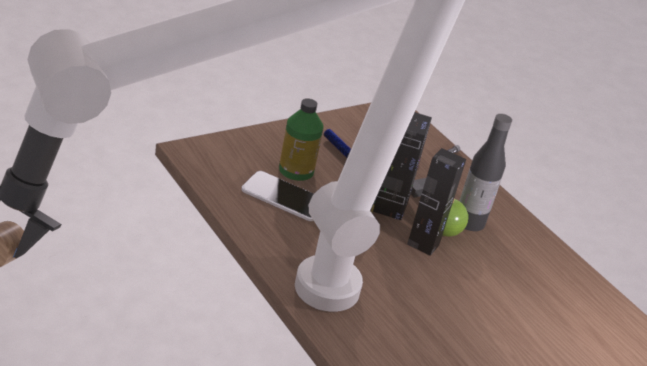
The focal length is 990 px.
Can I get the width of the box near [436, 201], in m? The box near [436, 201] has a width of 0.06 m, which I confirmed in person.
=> 0.06 m
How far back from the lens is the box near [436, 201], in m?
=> approximately 1.85 m
